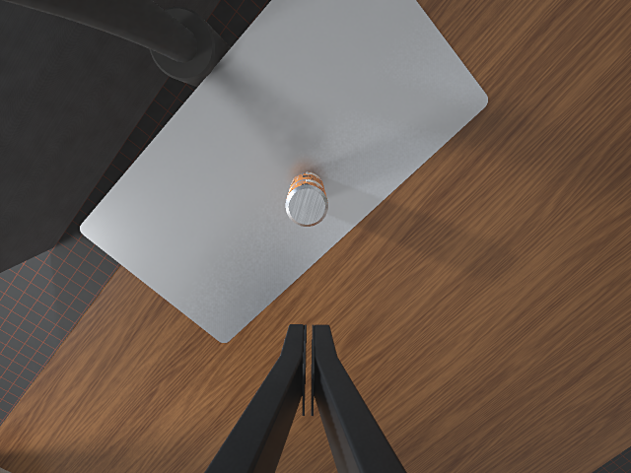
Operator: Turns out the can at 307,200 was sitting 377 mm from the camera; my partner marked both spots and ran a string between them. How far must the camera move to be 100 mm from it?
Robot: That comes to 277 mm.
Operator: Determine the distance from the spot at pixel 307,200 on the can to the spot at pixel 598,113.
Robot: I get 442 mm.
